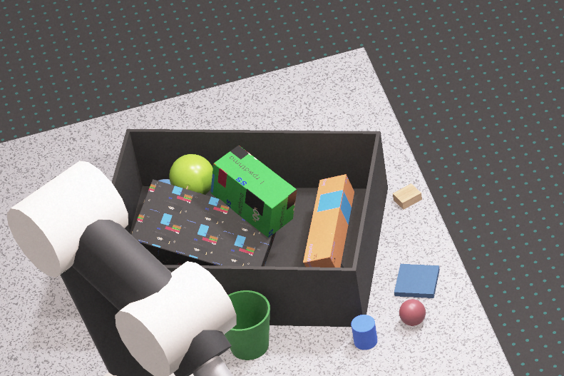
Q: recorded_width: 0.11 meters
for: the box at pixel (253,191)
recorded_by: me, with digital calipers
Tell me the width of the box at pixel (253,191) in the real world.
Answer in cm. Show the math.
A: Physical size = 11.0 cm (as stated)
No estimate is needed, so the answer is 11.0 cm.
